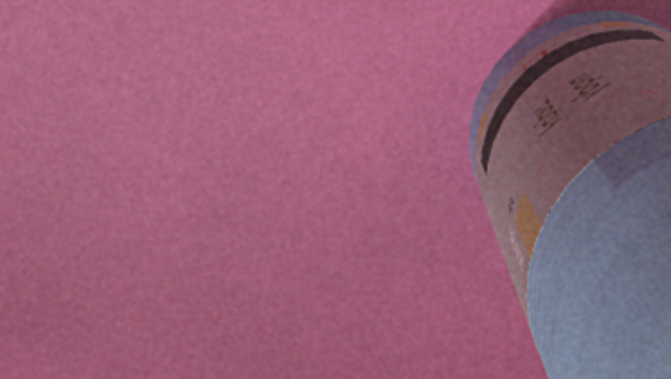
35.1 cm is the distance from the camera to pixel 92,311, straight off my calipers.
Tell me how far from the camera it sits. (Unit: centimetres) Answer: 35.1 cm.
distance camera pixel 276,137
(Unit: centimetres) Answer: About 33.2 cm.
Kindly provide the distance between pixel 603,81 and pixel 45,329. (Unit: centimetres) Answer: About 20.2 cm.
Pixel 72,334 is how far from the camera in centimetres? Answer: About 35.4 cm.
